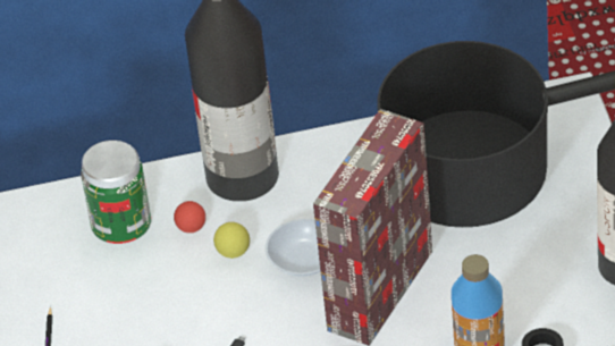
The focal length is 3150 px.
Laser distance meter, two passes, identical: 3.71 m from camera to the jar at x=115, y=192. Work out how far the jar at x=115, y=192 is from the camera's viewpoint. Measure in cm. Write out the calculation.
Depth ≈ 371.0 cm, as given
Answer: 371.0 cm
